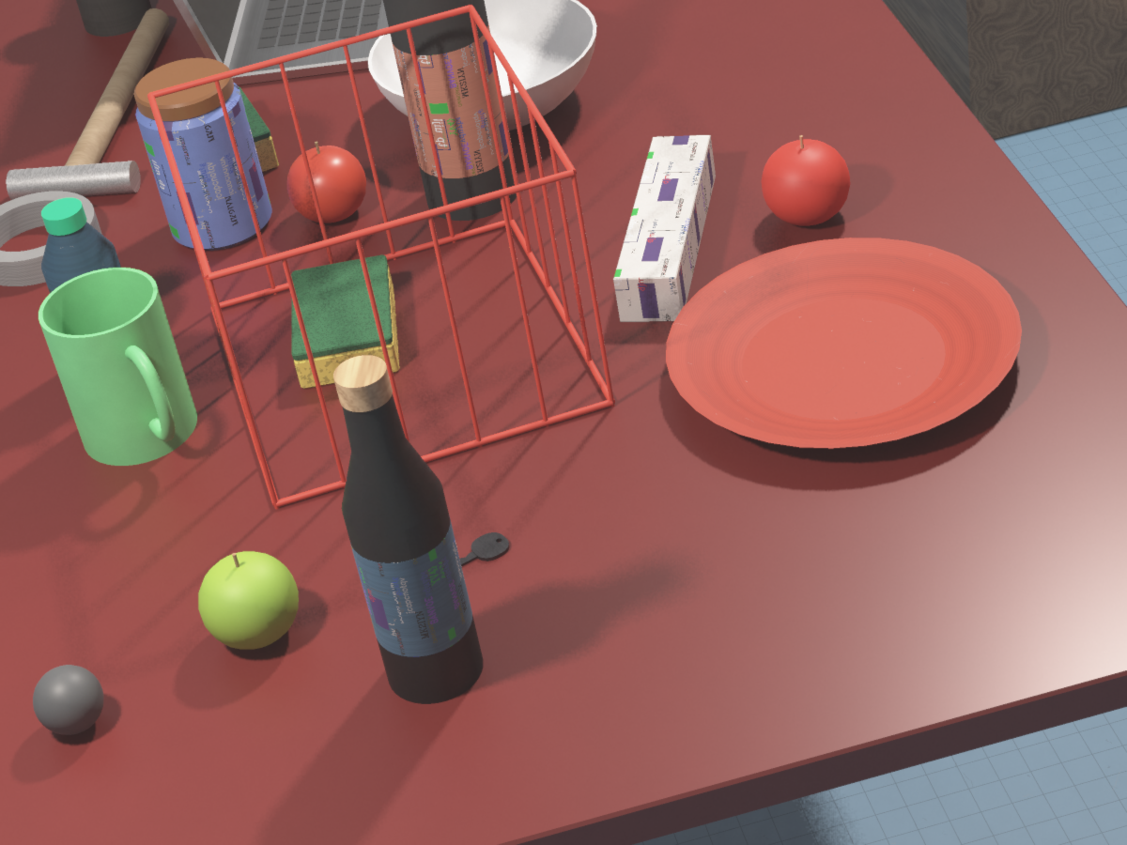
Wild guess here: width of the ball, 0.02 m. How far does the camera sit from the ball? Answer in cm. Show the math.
Actual size ≈ 4.2 cm
Endpoints: (33, 699), (103, 699)
Size in the image = 103 − 33 = 70 px
Focal length ≈ 2230 px
Distance = focal length × actual size / size in the image = 2230 × 4.2 / 70 = 133.8 cm
